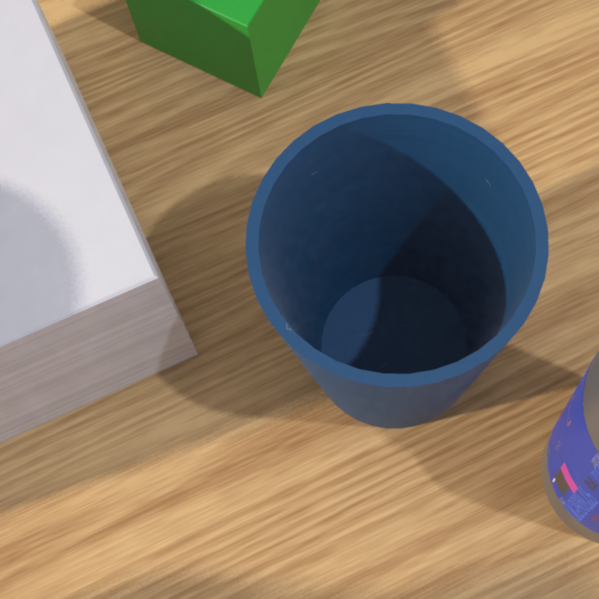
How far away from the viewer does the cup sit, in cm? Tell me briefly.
Measured from the camera, the cup is 37.3 cm away.
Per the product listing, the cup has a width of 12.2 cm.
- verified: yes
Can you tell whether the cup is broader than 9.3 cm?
Yes
